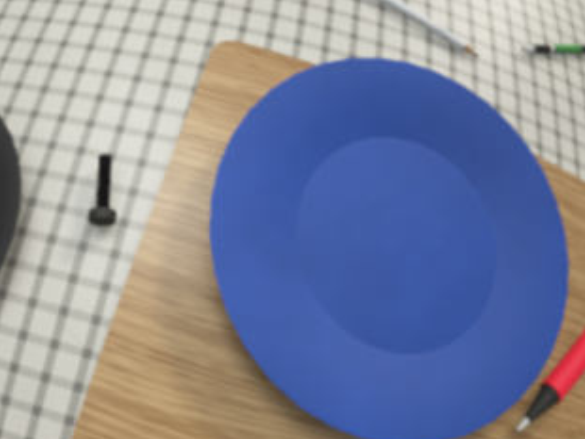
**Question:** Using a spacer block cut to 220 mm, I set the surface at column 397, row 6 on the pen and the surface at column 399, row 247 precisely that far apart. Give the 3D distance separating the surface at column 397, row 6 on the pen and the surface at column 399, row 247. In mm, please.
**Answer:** 220 mm

